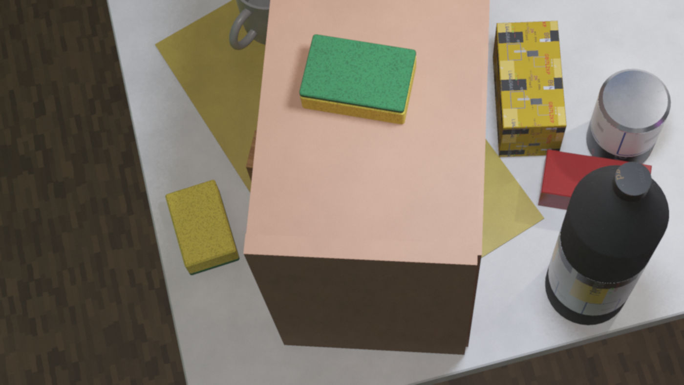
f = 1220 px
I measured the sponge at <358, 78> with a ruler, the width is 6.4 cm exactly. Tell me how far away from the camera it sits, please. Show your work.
Physical size ≈ 6.4 cm (as stated)
Opposite edges: (351, 115), (363, 41)
Apparent size = √((363 - 351)² + (115 - 41)²) = 75 px
Distance from the camera = focal length · physical size / apparent size = 1220 · 6.4 / 75 = 104.1 cm
